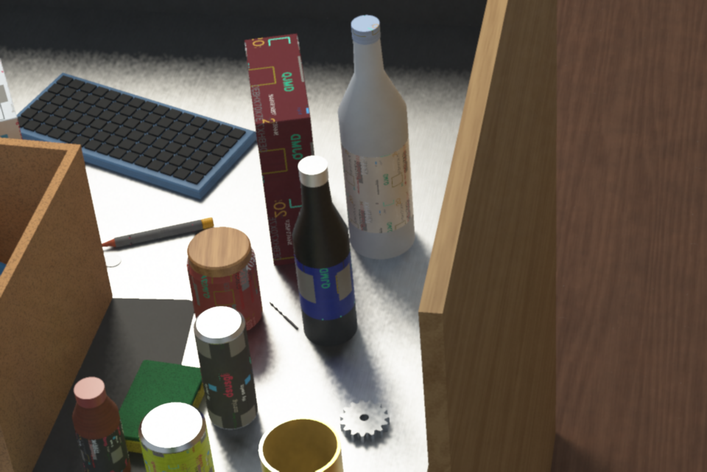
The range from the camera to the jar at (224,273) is 6.5 ft.
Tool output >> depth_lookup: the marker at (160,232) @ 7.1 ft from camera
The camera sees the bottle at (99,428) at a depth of 6 ft.
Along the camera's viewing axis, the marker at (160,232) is 7.1 ft out.
